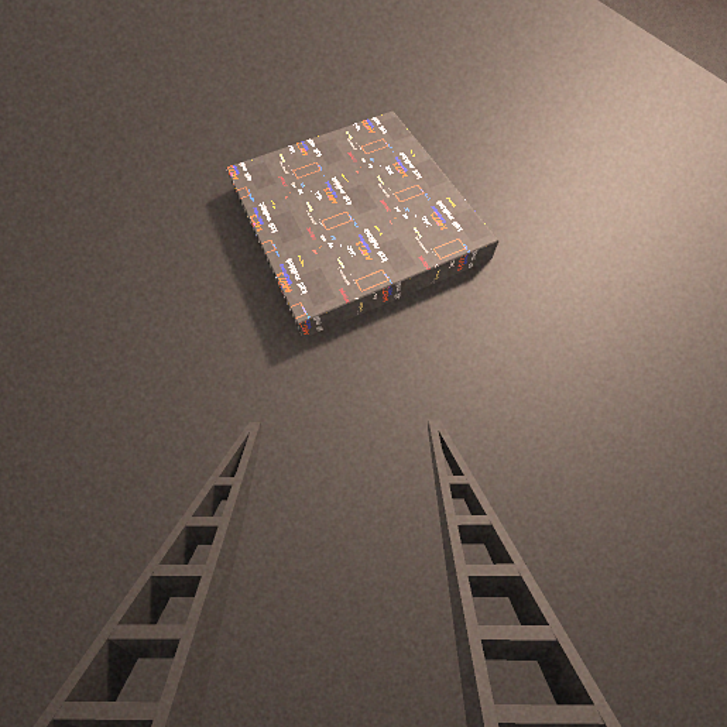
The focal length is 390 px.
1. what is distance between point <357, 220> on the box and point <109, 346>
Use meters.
0.216 m.
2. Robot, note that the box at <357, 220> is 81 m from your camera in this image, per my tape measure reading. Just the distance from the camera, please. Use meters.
Roughly 0.314 m. The 81 m figure must have the wrong number or unit.
